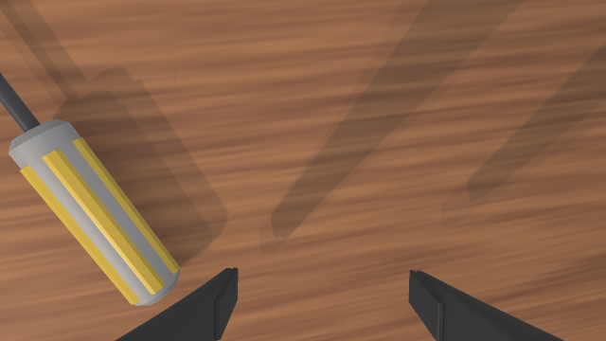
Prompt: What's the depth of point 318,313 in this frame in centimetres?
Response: 19.2 cm

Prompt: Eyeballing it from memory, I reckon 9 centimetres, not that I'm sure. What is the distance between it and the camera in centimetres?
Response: 19.2 cm

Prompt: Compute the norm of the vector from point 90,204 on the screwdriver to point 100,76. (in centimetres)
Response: 5.1 cm

